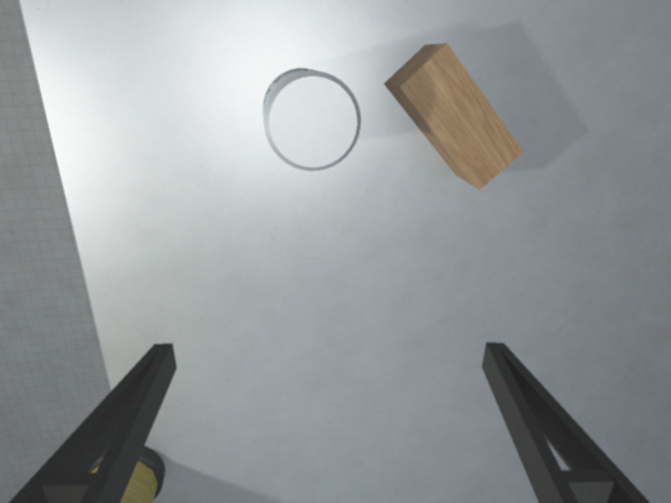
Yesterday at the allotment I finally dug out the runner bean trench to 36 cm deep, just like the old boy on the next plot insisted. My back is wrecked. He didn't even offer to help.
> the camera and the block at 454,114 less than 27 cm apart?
No.
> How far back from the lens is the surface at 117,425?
7 cm.
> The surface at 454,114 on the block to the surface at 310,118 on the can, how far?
14 cm.
